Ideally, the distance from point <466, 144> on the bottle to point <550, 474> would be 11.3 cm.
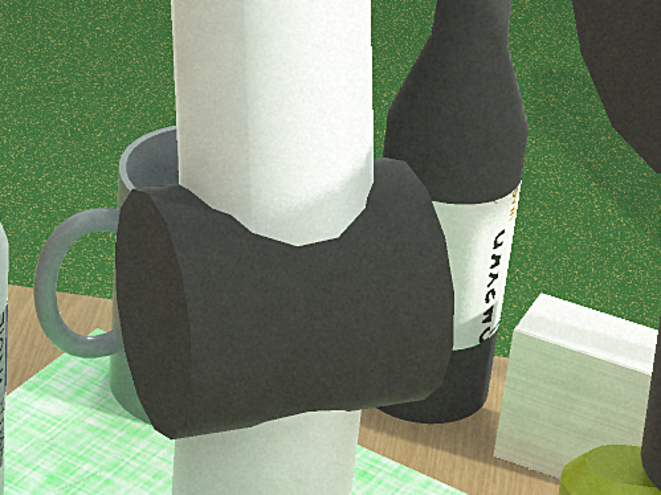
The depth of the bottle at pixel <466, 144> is 97.4 cm.
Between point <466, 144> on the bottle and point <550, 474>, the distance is 15.4 cm.
